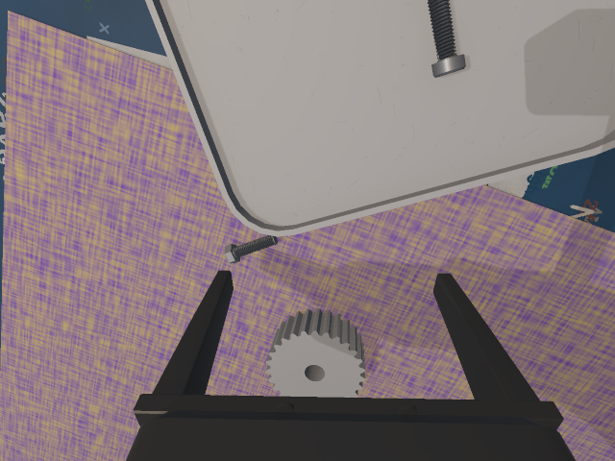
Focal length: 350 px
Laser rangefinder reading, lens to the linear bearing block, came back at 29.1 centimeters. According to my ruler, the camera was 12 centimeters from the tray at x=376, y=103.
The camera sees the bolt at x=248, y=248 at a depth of 14 centimeters.
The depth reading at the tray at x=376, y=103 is 12 centimeters.
